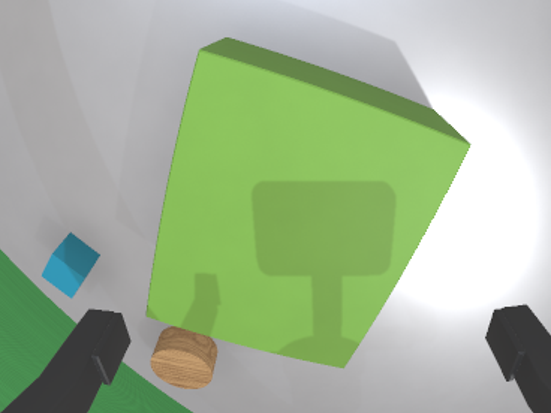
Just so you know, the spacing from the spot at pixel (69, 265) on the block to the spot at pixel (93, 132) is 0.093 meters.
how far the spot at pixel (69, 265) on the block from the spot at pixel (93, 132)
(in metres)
0.093 meters
